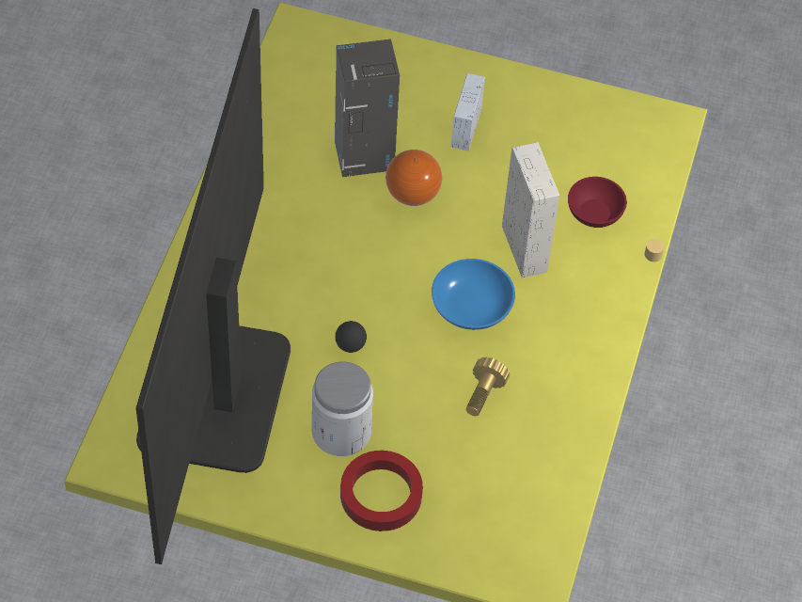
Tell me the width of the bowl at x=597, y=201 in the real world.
0.08 m
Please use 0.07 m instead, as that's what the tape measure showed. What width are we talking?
0.07 m
